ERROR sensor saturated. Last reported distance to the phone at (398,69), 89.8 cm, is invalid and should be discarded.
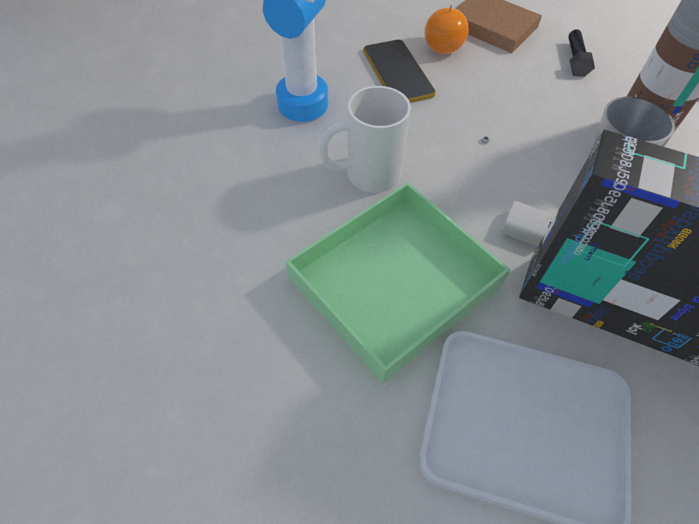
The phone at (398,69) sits 76.6 cm from the camera.
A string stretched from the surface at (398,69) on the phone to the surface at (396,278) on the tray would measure 36.6 cm.
